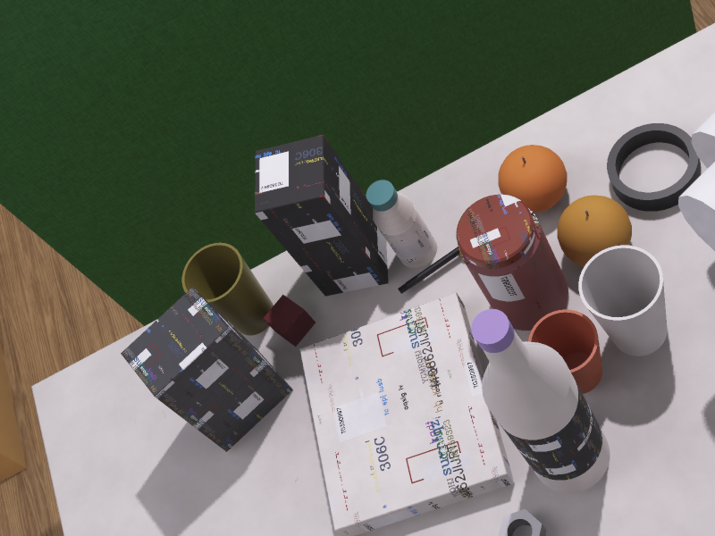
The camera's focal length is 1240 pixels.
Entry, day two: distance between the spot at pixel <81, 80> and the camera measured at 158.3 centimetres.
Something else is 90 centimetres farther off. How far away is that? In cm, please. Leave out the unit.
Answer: 248.3
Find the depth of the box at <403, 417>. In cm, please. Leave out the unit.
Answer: 124.9
